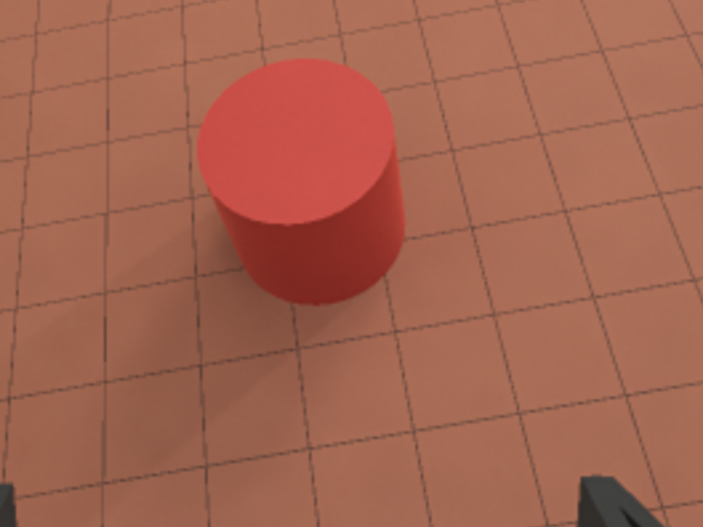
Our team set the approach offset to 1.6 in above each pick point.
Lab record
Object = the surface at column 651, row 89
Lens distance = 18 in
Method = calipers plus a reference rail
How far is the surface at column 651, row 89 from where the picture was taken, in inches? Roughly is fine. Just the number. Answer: 18
